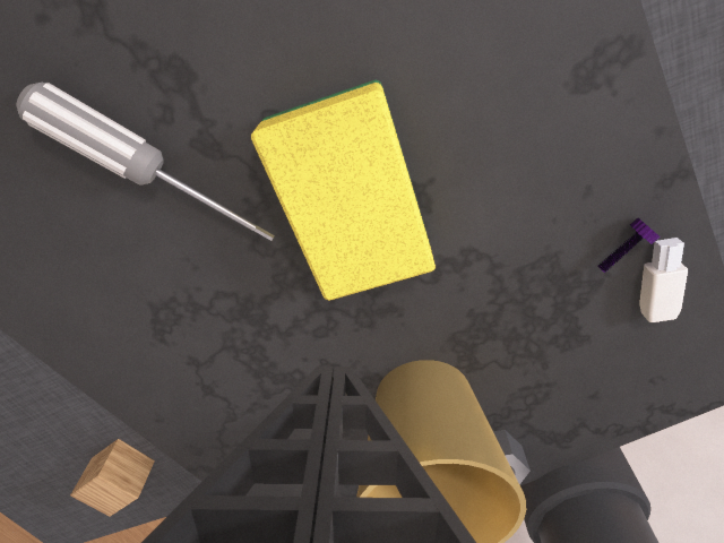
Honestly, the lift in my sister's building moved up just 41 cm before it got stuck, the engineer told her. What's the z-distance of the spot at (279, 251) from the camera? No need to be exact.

26 cm

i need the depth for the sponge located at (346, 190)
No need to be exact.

21 cm

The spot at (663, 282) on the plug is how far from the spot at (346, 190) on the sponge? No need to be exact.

18 cm

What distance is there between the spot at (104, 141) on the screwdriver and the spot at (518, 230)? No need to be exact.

20 cm

